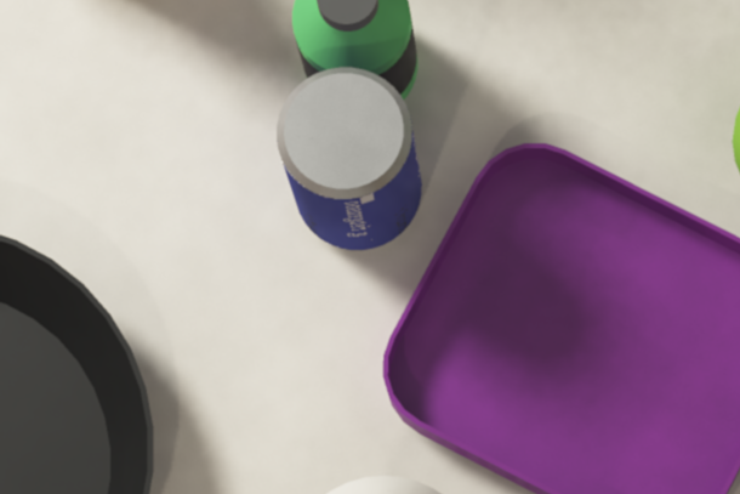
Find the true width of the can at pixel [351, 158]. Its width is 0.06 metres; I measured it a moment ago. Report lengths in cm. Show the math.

Real size ≈ 6.0 cm (your figure)
Answer: 6.0 cm
